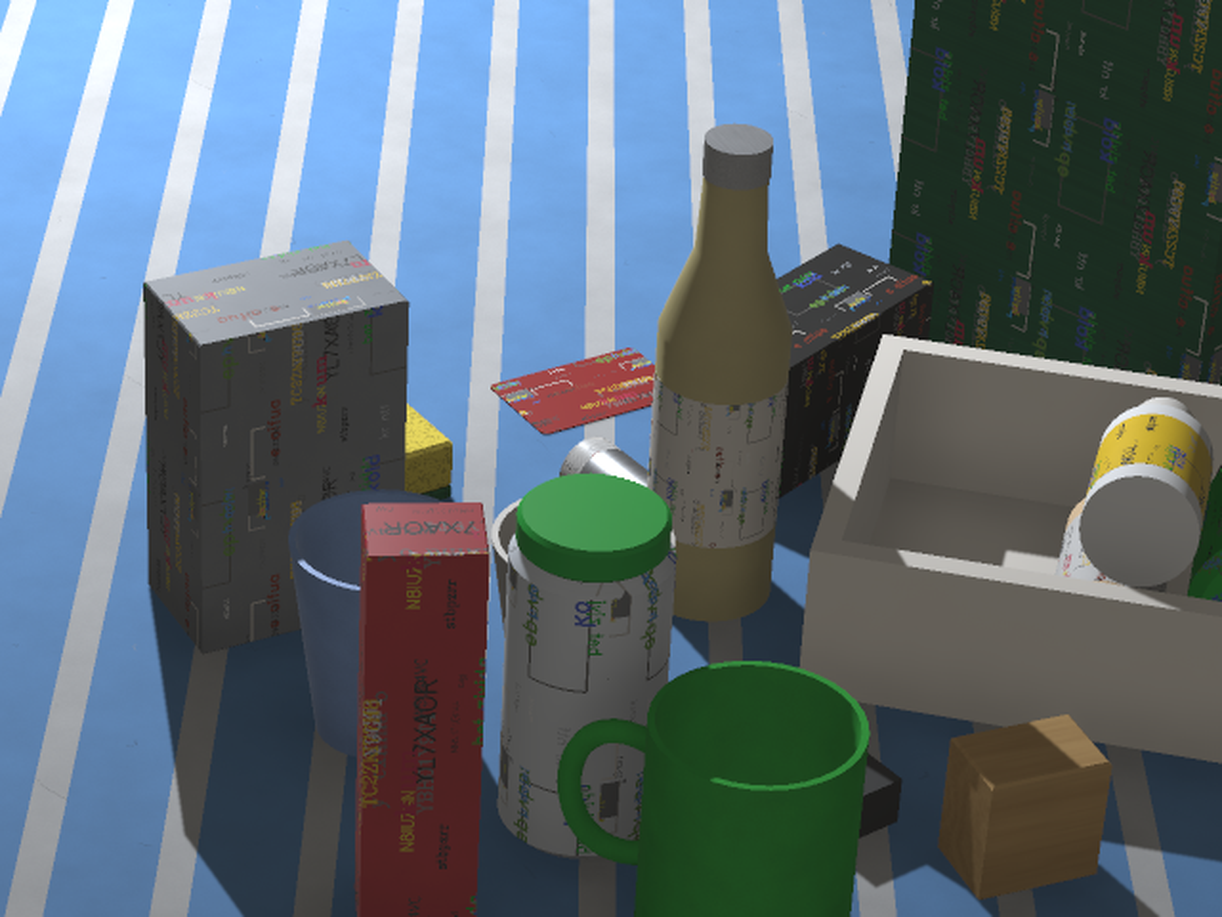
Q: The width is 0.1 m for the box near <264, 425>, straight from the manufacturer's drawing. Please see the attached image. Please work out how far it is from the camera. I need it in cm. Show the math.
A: Real span = 10.0 cm (from the question)
Edges: (148, 449), (403, 444)
Apparent span = √((403 − 148)² + (449 − 444)²) = 255 px
Focal length ≈ 3780 px
Depth = focal length × real span / apparent span = 3780 × 10.0 / 255 = 148.2 cm
